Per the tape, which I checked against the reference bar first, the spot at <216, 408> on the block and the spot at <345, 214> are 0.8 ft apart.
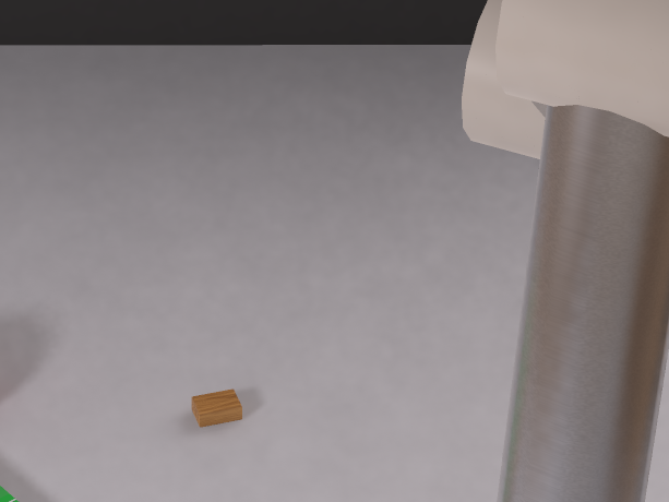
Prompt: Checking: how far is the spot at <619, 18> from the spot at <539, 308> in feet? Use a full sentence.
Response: The distance from the spot at <619, 18> to the spot at <539, 308> is 0.5 ft.

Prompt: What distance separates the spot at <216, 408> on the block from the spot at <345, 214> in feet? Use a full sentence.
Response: The distance from the spot at <216, 408> on the block to the spot at <345, 214> is 0.8 ft.

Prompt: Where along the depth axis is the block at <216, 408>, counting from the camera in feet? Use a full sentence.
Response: The block at <216, 408> has a depth from the camera of 6.5 ft.

